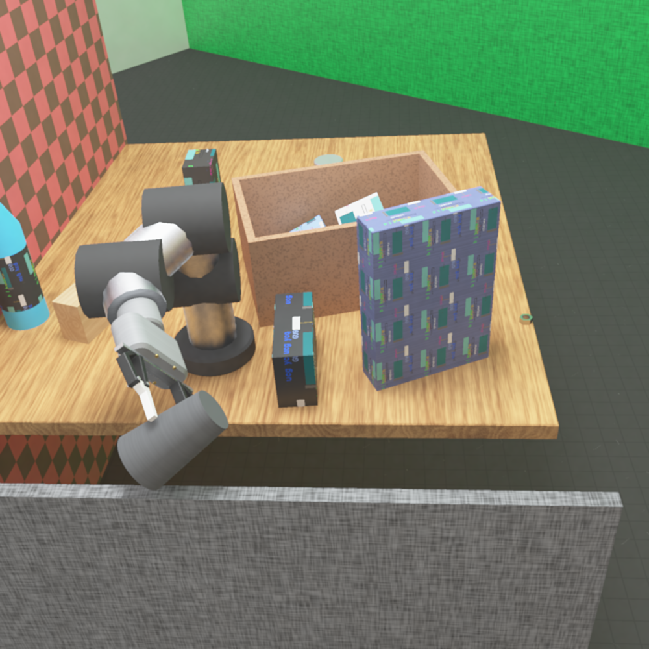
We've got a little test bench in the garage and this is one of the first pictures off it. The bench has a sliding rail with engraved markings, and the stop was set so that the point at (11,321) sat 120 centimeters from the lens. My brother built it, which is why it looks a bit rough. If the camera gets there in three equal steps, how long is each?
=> 40 centimeters
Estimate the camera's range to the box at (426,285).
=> 96.3 centimeters
